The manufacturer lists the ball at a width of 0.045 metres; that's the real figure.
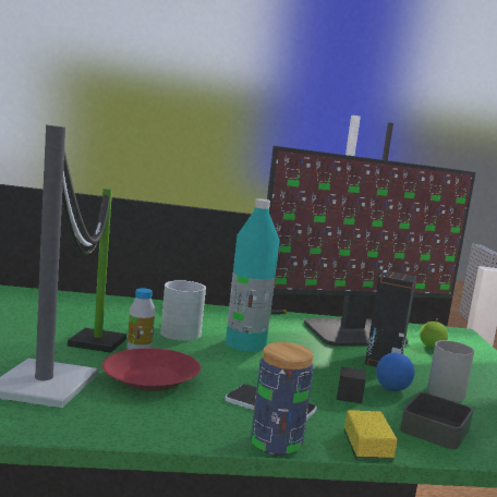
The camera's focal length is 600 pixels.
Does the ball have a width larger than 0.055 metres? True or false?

false

